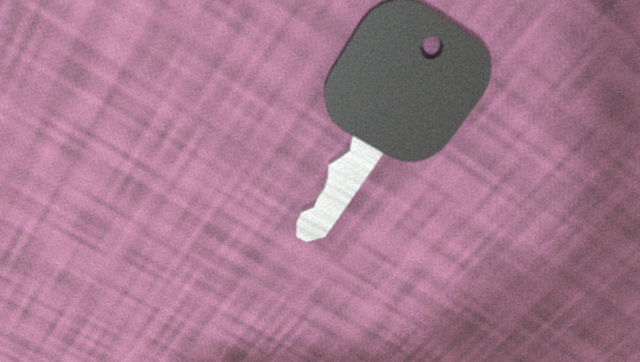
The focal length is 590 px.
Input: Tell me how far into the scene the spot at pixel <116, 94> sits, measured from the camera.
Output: ~11 cm
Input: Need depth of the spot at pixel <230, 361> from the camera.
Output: ~14 cm
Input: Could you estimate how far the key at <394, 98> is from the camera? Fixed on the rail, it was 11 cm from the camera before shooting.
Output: 11 cm
